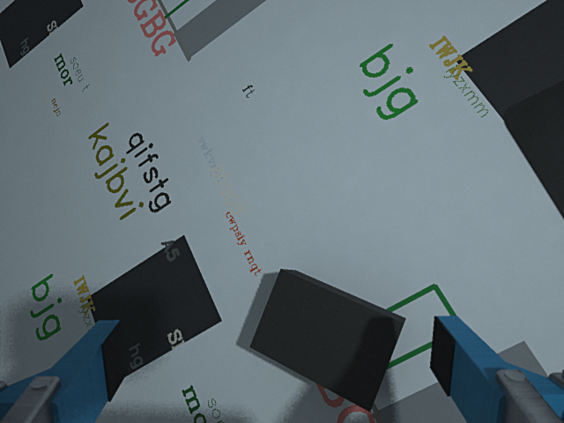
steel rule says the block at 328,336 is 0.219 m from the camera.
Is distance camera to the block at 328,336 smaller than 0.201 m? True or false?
false
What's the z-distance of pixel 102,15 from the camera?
The camera is 0.359 m from pixel 102,15.
